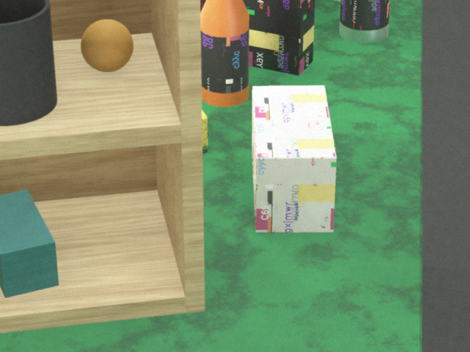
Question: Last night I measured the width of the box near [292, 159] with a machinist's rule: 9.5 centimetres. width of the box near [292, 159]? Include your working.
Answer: Physical size = 9.5 cm, as given
No estimate is needed, so the answer is 9.5 cm.
